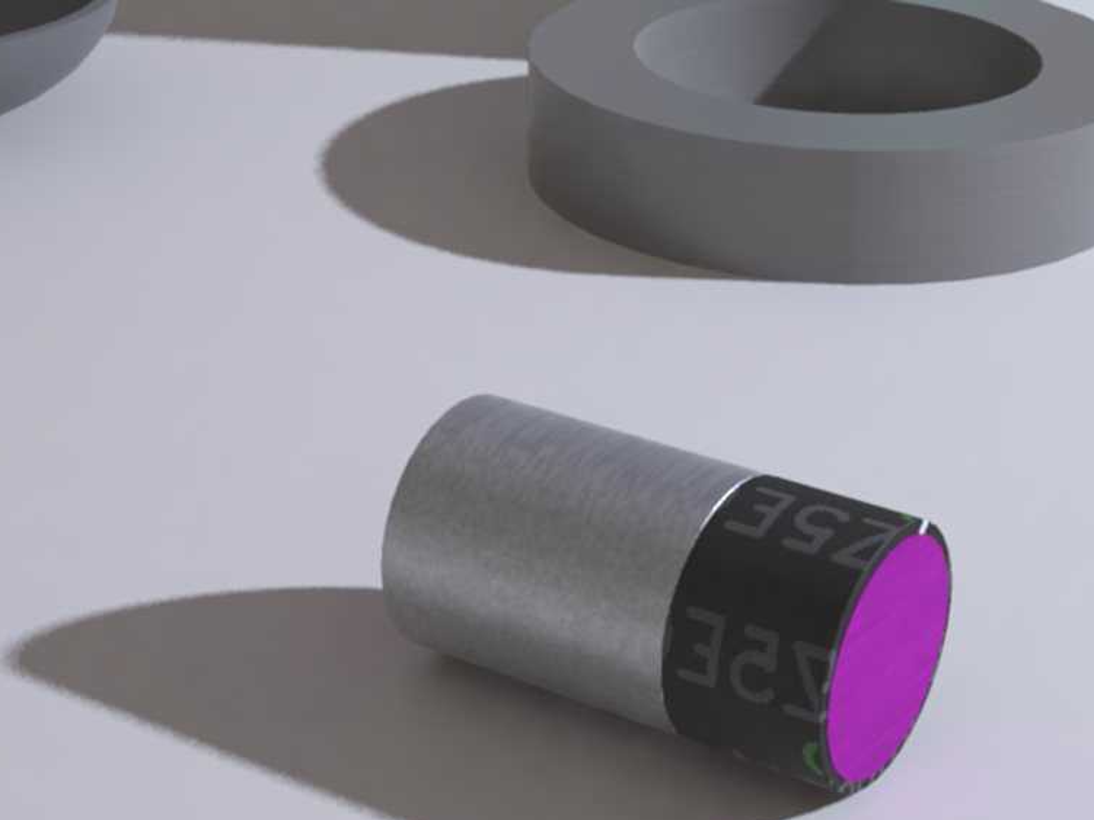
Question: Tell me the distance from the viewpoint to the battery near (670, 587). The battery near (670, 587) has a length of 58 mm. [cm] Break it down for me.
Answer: Physical span ≈ 5.8 cm (from the question)
Edges: (395, 493), (936, 673)
Span in pixels = √((936 - 395)² + (673 - 493)²) = 570 px
Focal length ≈ 2640 px
Depth = focal length × physical span / span in pixels = 2640 × 5.8 / 570 = 26.9 cm
